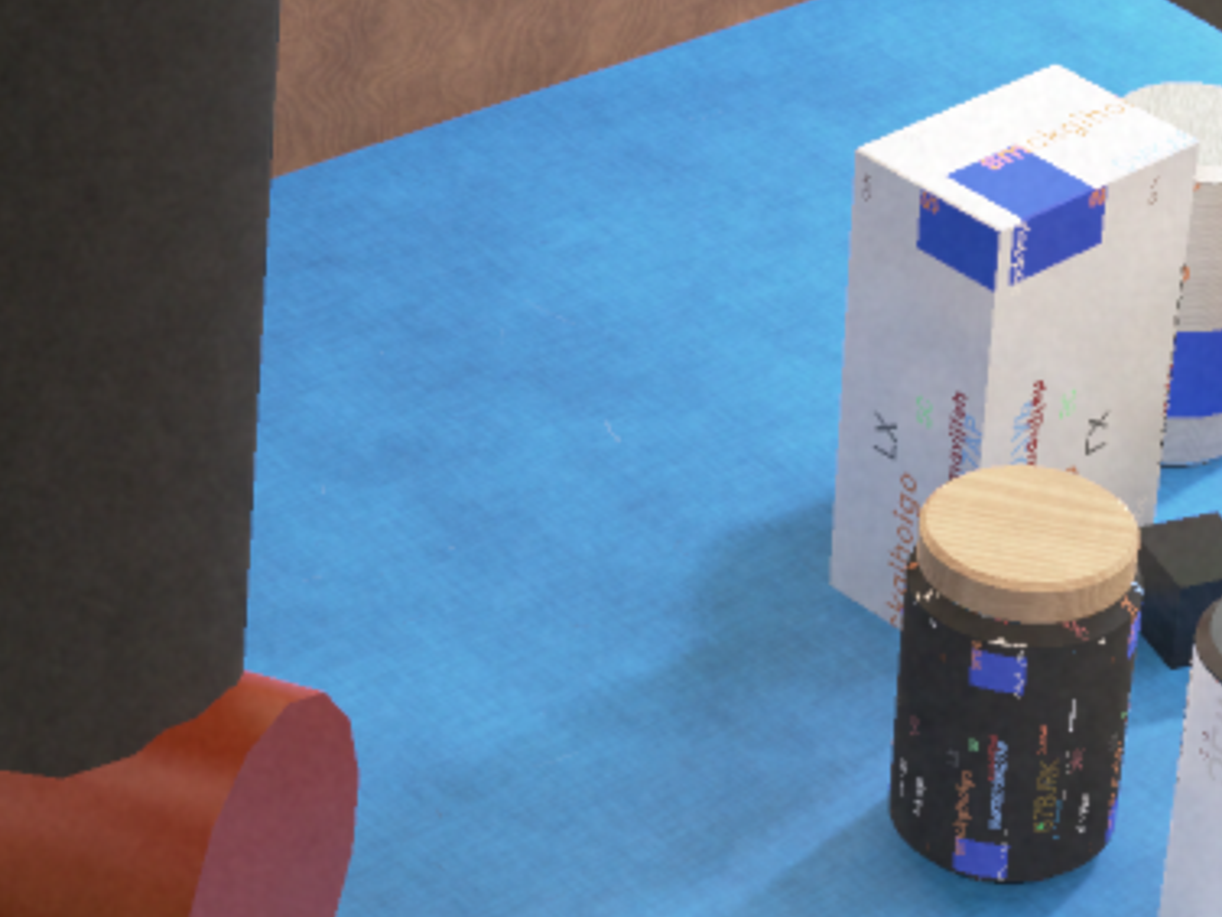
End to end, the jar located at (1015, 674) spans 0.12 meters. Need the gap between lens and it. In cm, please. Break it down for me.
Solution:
True size ≈ 12.0 cm (your figure)
Edge pixels: (990, 882), (1036, 466)
Size in pixels = √((1036 − 990)² + (882 − 466)²) = 419 px
Focal length ≈ 4200 px
Distance = focal length × true size / size in pixels = 4200 × 12.0 / 419 = 120.3 cm
